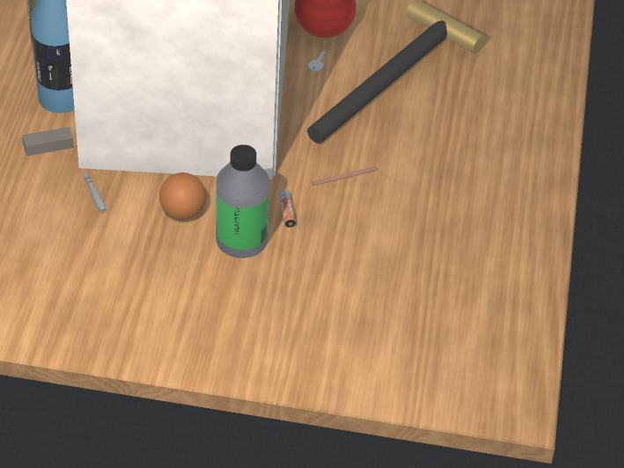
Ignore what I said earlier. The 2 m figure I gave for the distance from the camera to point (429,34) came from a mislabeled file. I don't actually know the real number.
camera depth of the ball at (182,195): 2.17 m.
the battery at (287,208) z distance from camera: 2.21 m.
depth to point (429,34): 2.41 m.
